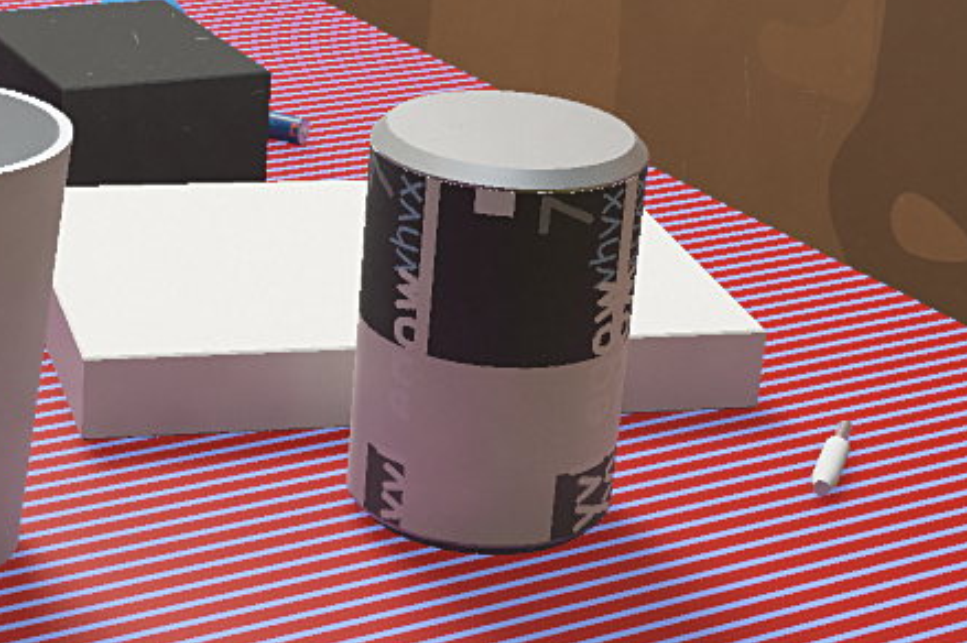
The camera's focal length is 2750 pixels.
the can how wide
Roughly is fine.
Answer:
0.07 m.
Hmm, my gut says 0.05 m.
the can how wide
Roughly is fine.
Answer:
0.07 m.
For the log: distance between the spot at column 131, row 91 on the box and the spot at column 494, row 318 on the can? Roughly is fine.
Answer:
0.29 m.
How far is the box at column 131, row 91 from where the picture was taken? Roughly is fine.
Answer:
0.96 m.
